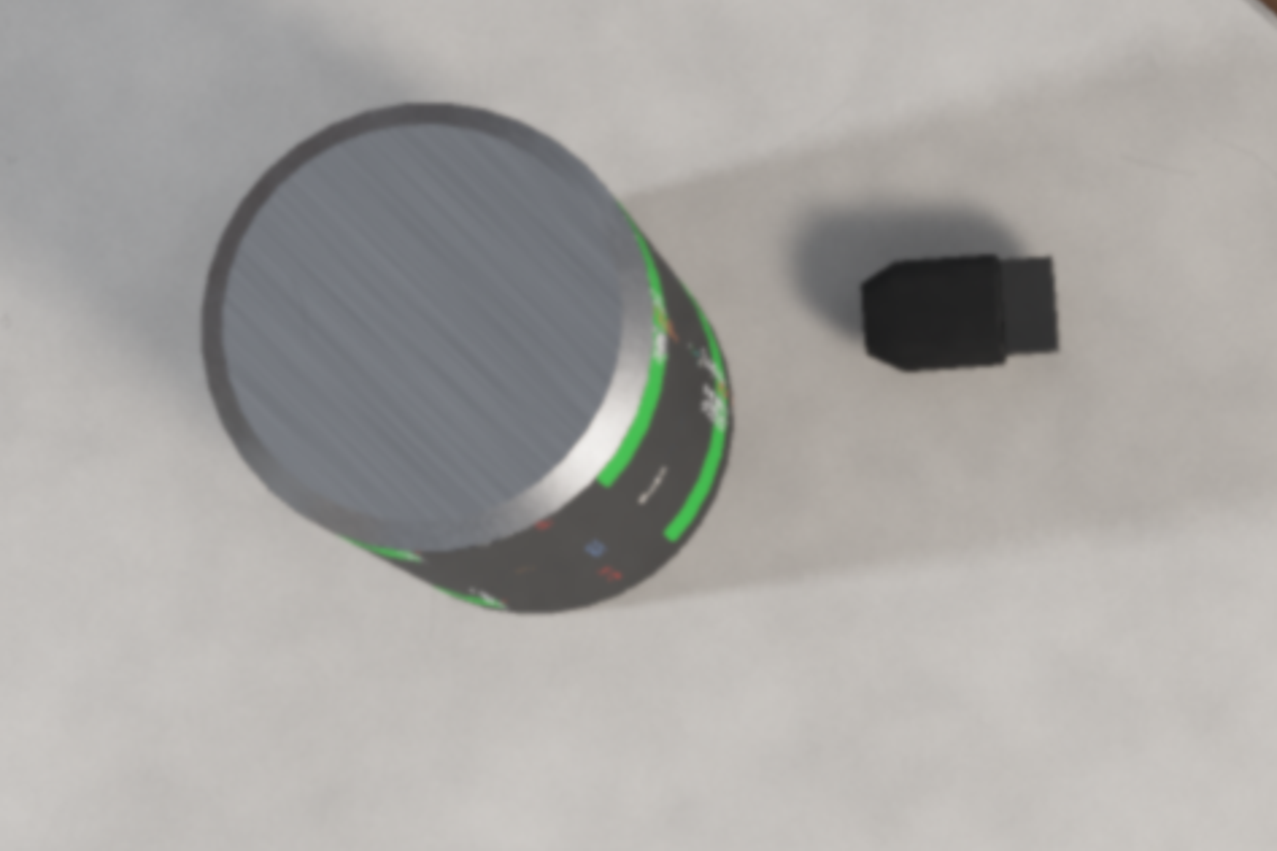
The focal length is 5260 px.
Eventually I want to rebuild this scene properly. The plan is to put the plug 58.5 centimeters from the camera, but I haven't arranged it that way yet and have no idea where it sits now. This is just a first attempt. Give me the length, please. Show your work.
Depth ≈ 87.3 cm
Edge pixels: (862, 319), (1056, 305)
Size in the image = √((1056 − 862)² + (319 − 305)²) = 195 px
Actual size = depth × size in the image ÷ focal length = 87.3 × 195 ÷ 5260 = 3.2 cm
